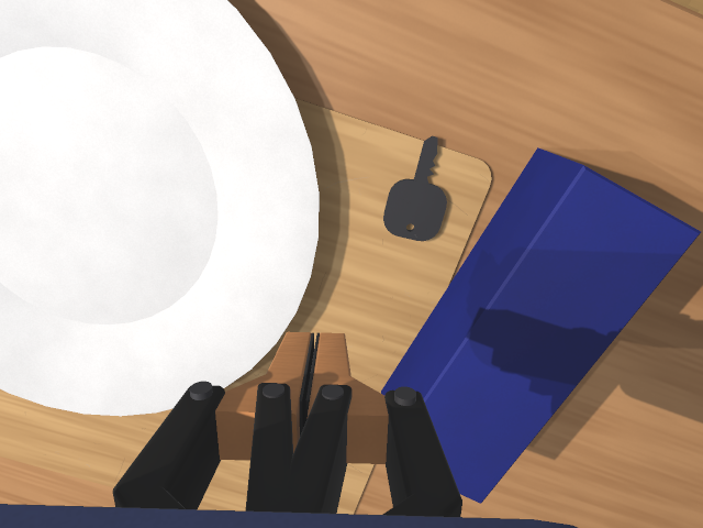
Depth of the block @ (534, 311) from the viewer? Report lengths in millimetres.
192
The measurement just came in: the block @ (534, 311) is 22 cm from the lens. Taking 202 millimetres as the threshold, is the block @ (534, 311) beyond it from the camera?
Yes
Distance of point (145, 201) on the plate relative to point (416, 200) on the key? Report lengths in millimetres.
149
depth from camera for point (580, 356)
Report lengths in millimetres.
227
